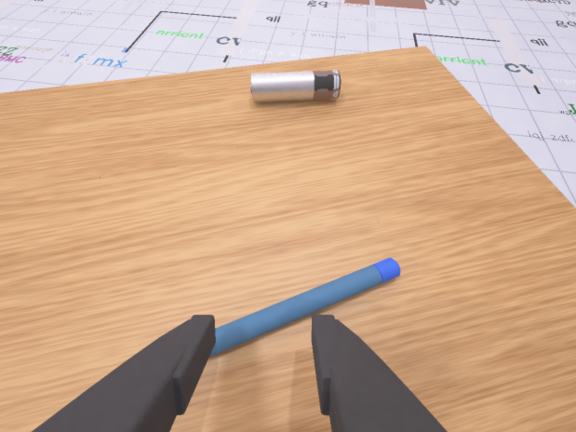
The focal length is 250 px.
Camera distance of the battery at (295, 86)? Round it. approximately 0.19m
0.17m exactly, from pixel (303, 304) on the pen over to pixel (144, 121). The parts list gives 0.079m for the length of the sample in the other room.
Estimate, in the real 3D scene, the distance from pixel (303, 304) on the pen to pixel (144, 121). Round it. 0.17m
